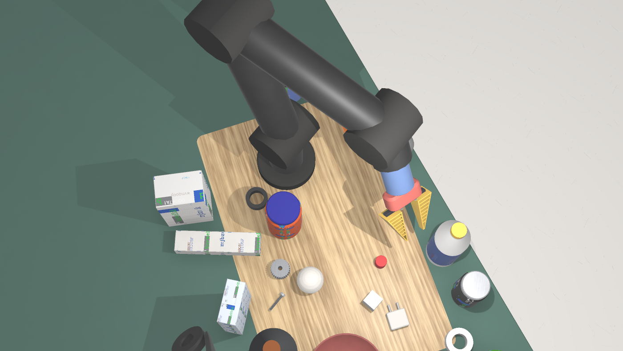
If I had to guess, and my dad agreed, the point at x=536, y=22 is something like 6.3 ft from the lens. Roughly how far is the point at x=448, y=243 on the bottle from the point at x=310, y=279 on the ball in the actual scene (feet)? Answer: The 3D distance between the point at x=448, y=243 on the bottle and the point at x=310, y=279 on the ball comes to 1 ft.
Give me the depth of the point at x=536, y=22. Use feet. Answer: The camera is separated from the point at x=536, y=22 by 8.7 ft.
